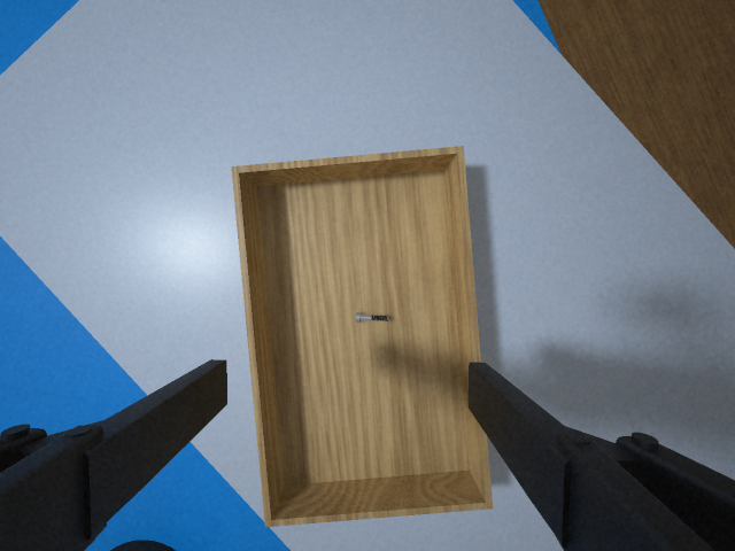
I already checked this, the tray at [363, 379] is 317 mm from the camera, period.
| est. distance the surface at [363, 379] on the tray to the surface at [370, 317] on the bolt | 69 mm |
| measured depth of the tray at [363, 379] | 317 mm |
